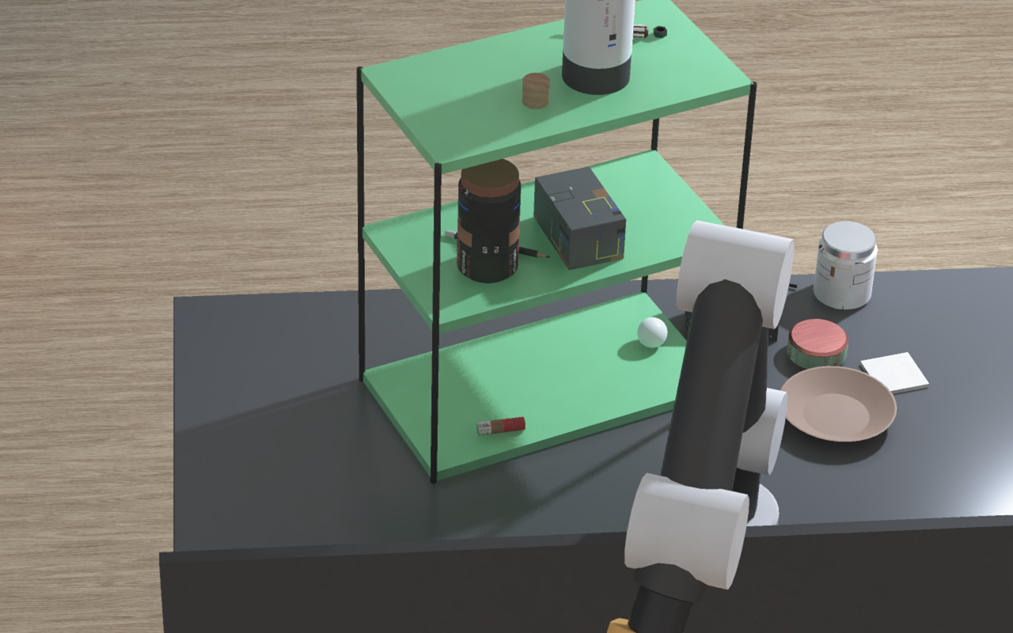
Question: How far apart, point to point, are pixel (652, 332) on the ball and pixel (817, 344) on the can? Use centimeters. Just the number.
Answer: 23

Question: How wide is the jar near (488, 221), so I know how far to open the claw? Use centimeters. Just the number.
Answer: 8

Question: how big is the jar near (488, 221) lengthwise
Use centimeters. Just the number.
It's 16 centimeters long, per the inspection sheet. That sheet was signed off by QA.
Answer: 16

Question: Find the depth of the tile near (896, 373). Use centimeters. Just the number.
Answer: 392

